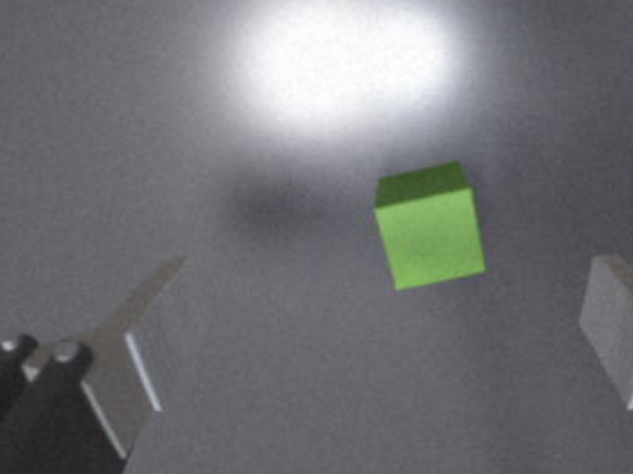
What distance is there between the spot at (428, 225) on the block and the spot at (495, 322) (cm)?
6.5 cm
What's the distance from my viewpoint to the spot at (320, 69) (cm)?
12.3 cm
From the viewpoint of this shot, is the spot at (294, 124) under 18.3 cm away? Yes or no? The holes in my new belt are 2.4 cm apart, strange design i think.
yes
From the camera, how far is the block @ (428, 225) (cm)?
11.2 cm
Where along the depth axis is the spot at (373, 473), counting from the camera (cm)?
20.7 cm
